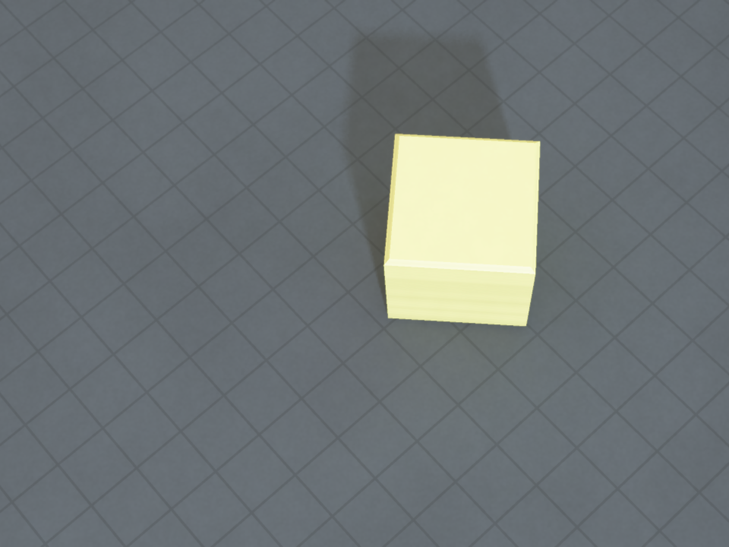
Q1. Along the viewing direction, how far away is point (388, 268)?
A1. 237 millimeters.

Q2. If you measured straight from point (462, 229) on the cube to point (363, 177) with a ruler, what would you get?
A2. 42 millimeters.

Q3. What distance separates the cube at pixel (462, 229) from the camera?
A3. 236 millimeters.

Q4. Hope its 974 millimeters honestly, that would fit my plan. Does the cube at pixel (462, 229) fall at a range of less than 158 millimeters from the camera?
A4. Nope.

